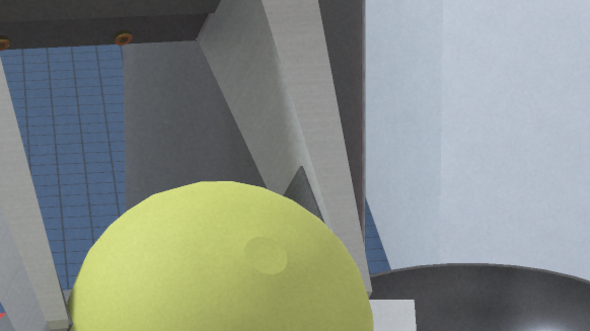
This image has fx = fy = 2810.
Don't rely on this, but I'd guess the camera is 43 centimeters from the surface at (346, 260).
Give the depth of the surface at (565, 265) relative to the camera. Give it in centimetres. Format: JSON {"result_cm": 308.6}
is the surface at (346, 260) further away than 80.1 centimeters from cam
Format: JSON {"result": false}
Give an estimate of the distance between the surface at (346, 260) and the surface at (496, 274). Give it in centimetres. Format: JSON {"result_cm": 77.2}
